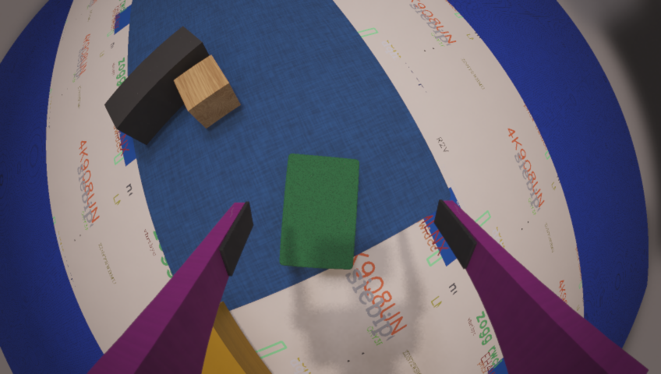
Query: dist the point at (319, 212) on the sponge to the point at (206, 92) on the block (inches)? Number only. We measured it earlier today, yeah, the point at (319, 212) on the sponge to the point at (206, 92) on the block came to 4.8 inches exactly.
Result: 4.8
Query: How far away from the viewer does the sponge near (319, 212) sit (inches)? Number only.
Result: 6.5
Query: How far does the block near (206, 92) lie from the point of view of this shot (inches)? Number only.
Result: 6
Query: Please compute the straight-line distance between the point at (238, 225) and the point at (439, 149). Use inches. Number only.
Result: 7.5
